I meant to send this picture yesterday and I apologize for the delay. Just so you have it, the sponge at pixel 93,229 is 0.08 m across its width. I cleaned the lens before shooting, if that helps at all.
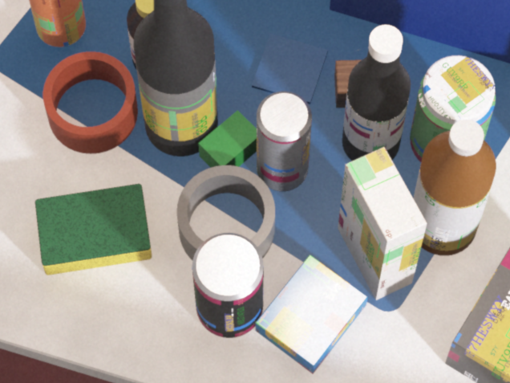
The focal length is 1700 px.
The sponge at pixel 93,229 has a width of 0.08 m.
